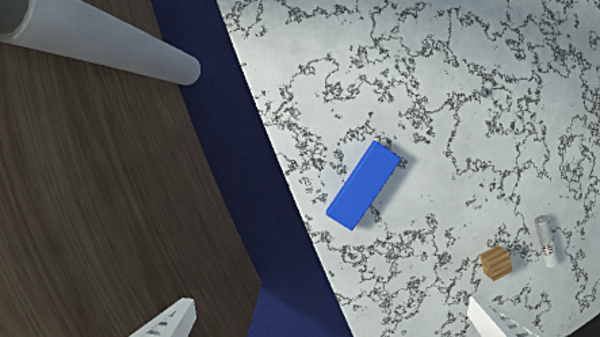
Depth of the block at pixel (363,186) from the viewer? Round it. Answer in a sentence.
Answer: I'd estimate 32 cm.
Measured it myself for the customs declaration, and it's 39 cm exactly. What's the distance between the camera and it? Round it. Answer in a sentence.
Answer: It's 39 cm.
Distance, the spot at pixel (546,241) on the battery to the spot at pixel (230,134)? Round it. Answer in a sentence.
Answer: It comes to 104 cm.
